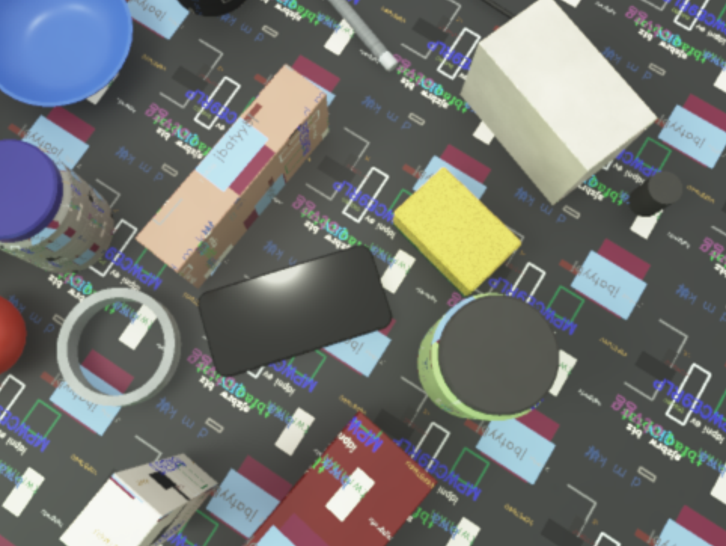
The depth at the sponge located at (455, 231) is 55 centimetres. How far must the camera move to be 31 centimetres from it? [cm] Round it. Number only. 24
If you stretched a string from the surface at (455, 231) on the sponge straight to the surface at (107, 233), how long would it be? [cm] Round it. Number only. 26
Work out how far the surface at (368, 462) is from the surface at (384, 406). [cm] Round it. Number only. 8
